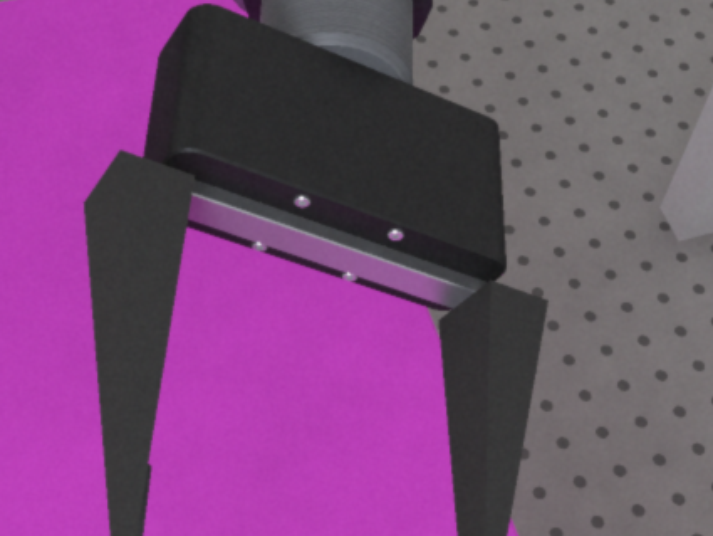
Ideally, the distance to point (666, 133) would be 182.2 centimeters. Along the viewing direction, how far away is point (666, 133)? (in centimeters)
162.8

